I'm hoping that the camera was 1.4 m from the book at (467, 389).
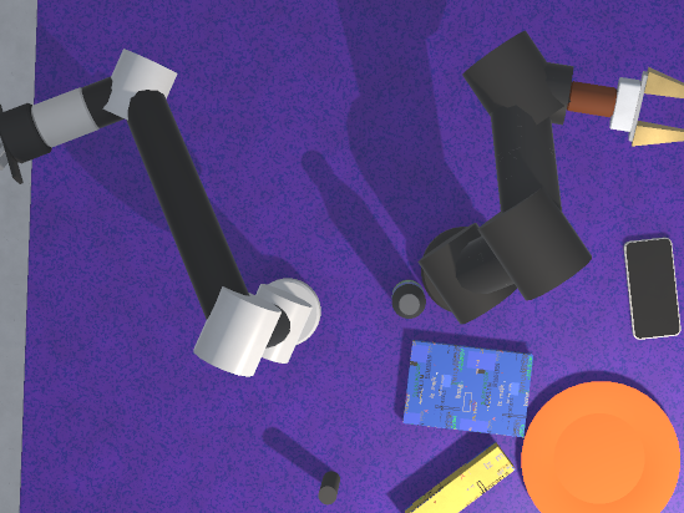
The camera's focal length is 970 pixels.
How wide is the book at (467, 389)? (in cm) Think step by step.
Distance from the camera ~ 155.6 cm
Edges: (463, 430), (473, 346)
Span in the image = sqrt((473 - 463)**2 + (430 - 346)**2) = 85 px
Physical span = distance from the camera * span in the image / focal length = 155.6 * 85 / 970 = 13.6 cm
